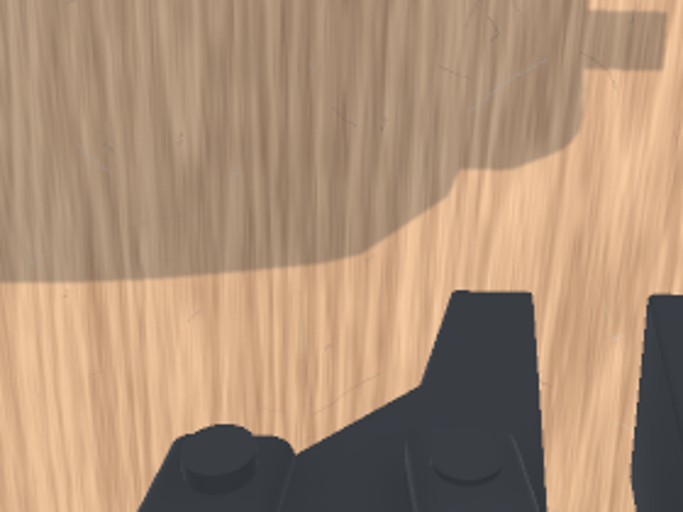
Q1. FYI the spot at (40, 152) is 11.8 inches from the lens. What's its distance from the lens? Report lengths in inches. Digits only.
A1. 11.8

